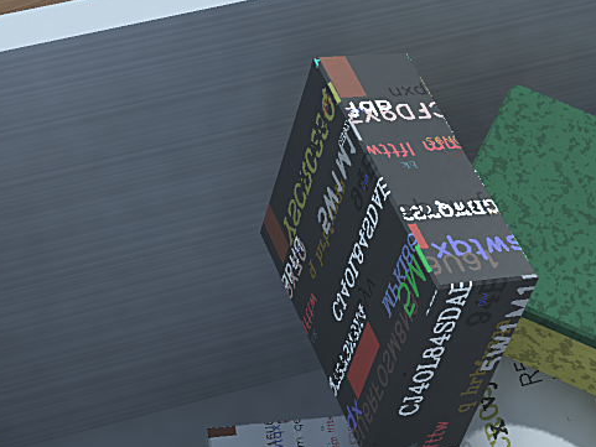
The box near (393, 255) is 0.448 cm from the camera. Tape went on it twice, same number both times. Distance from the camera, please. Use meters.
Roughly 0.448m. The 0.448 cm figure must have the wrong number or unit.
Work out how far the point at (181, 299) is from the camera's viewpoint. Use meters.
0.605m
